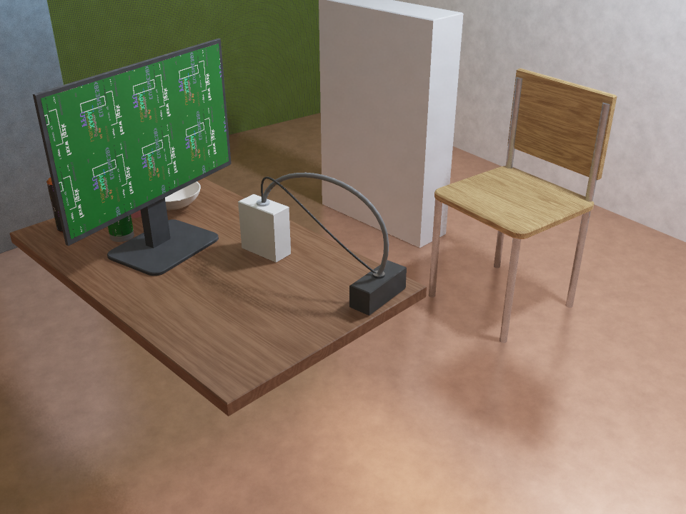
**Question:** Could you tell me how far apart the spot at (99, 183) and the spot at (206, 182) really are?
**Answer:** 2ft

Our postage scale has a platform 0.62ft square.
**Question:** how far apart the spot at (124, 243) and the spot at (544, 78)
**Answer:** 5ft

